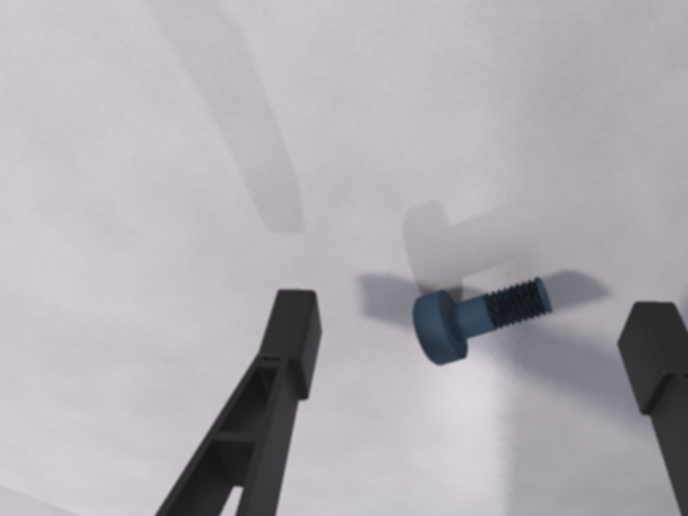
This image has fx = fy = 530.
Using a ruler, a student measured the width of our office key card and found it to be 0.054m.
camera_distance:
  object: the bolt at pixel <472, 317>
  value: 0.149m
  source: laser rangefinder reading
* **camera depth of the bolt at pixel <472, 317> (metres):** 0.149
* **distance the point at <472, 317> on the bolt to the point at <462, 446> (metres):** 0.101
